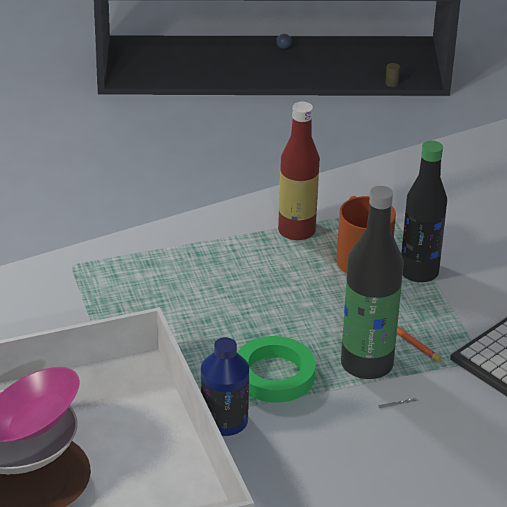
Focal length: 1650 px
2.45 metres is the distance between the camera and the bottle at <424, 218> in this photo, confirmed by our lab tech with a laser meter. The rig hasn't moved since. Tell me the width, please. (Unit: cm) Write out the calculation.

Depth = 245.0 cm (from the question)
Opposite edges: (406, 209), (445, 213)
Apparent size = √((445 - 406)² + (213 - 209)²) = 39 px
Physical size = depth × apparent size / focal length = 245.0 × 39 / 1650 = 5.8 cm
